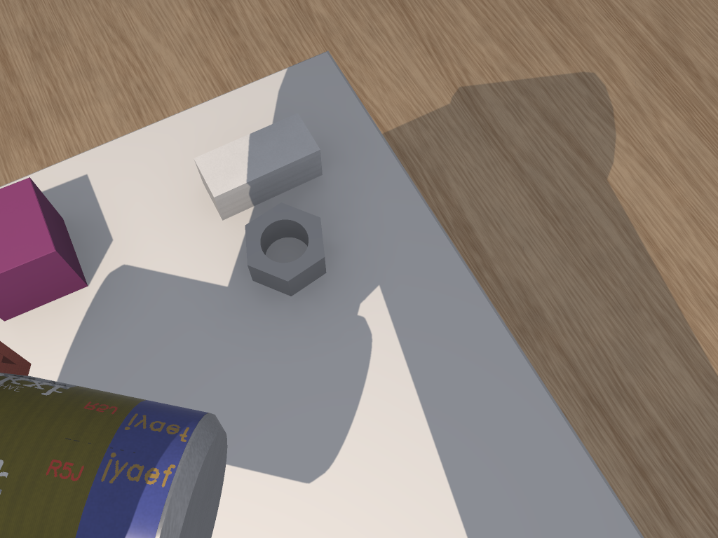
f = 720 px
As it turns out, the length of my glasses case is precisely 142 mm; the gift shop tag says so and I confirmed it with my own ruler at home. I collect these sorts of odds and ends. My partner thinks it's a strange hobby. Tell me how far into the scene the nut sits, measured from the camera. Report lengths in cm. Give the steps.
Physical span ≈ 3.8 cm
Endpoints: (247, 253), (323, 245)
Apparent span = √((323 − 247)² + (253 − 245)²) = 76 px
Distance = focal length × physical span ÷ apparent span = 720 × 3.8 ÷ 76 = 36.0 cm
